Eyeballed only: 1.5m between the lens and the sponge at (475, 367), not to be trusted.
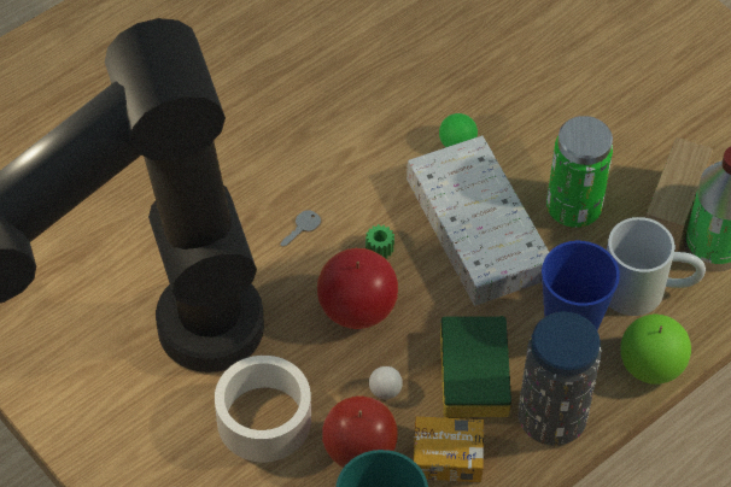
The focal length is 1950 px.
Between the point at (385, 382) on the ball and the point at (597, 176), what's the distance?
0.31m
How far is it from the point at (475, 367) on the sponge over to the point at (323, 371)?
0.16m
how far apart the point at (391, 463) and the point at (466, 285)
0.26m
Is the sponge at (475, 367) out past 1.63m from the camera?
yes
